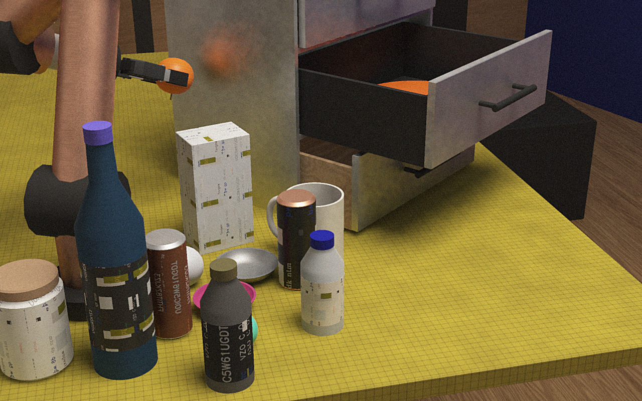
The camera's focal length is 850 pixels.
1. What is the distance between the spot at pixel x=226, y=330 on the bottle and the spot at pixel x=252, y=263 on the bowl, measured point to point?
308 millimeters
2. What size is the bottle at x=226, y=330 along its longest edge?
158 millimeters
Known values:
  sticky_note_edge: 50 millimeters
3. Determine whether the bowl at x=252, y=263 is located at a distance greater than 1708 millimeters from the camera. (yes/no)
no
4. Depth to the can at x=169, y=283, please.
1025 millimeters
